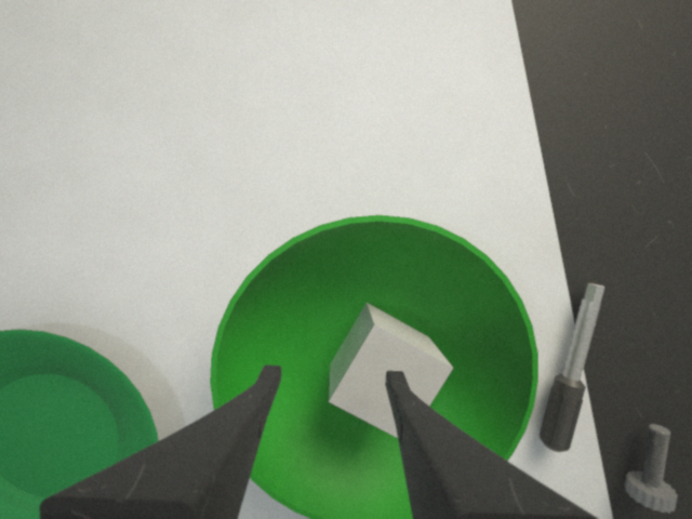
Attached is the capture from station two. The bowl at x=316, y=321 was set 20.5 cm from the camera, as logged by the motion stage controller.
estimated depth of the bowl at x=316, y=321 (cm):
20.5
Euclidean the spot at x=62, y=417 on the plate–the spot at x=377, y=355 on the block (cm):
19.8
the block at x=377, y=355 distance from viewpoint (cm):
16.3
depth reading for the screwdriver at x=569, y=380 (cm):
20.5
